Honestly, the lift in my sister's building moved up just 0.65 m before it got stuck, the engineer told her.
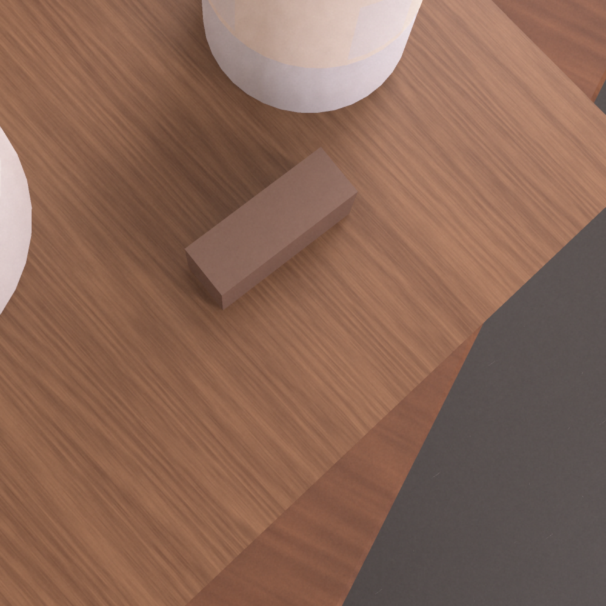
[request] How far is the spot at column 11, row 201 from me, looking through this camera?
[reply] 0.331 m
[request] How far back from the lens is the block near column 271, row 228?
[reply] 0.341 m
